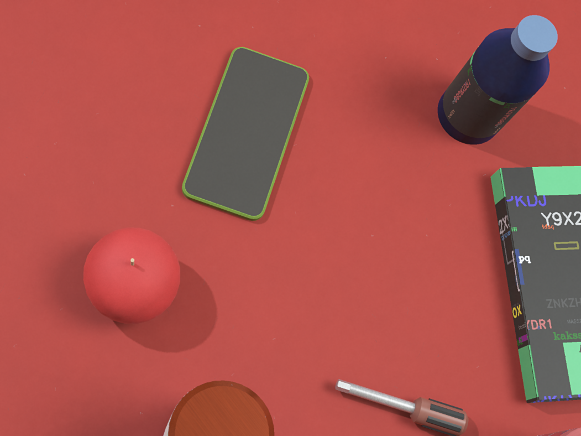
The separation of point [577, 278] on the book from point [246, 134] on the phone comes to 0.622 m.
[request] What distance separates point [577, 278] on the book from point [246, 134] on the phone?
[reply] 0.622 m, going by the figure you gave.
